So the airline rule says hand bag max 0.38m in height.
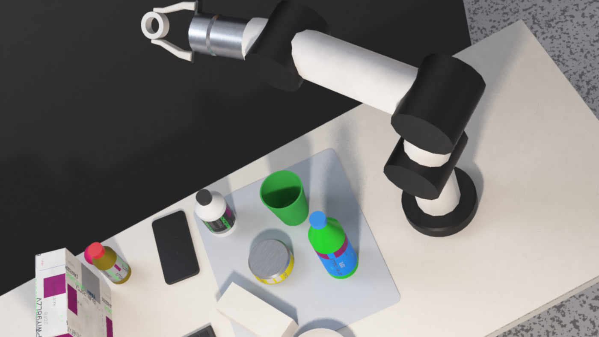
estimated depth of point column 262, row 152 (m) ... 2.77
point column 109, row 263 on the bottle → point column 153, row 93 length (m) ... 0.53
